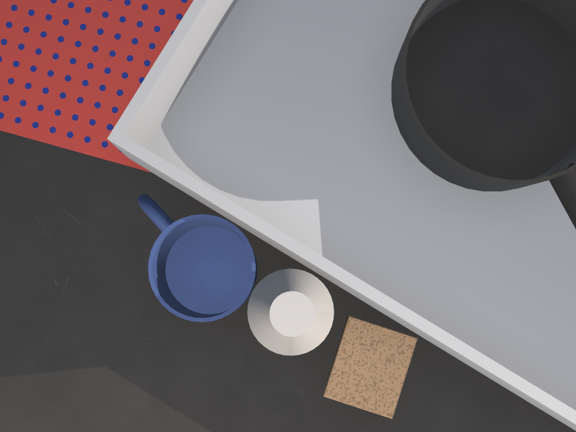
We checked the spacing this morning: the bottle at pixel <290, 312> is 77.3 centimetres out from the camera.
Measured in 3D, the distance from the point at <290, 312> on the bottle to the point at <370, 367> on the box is 18.5 centimetres.
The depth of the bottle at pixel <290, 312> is 77.3 centimetres.
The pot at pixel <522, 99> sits 96.6 centimetres from the camera.
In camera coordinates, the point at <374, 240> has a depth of 96 centimetres.
